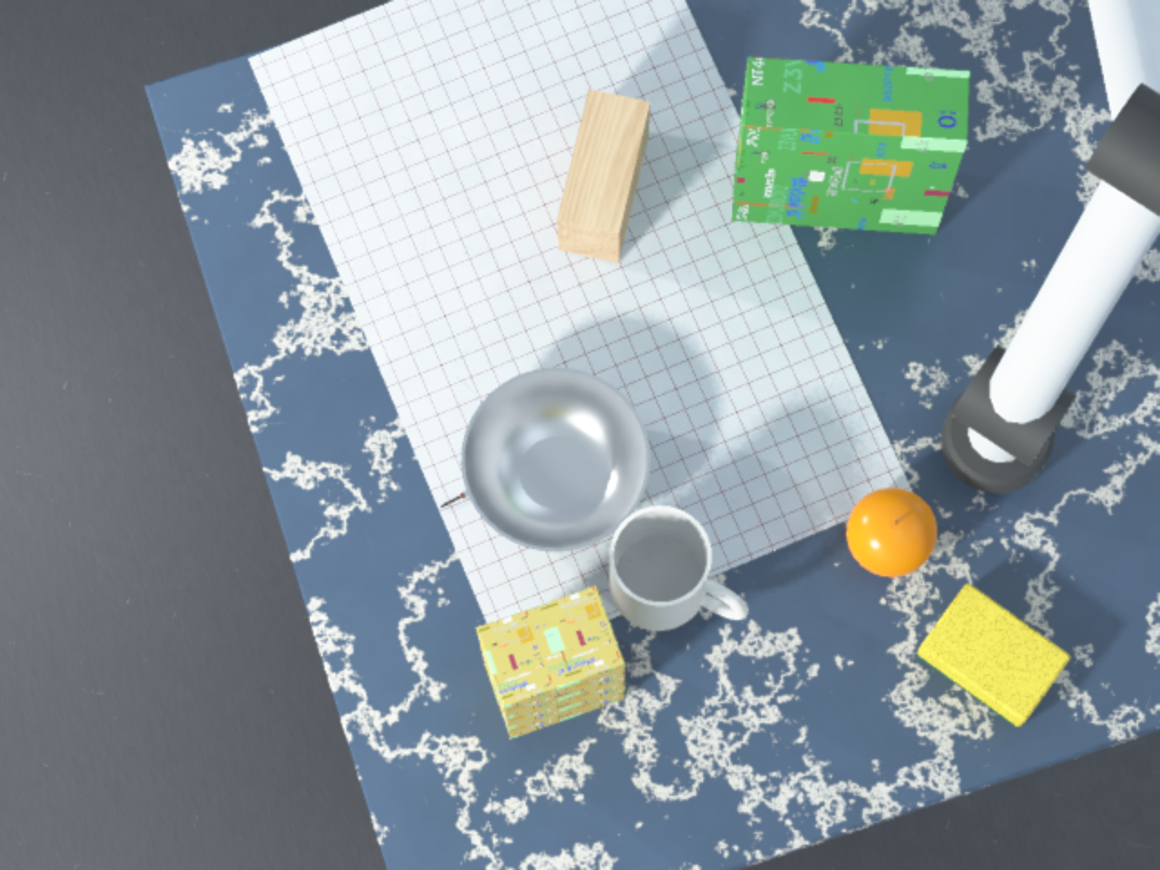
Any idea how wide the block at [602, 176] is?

0.05 m

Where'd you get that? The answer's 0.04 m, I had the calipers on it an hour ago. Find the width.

0.04 m

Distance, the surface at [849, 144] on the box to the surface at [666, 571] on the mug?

0.27 m

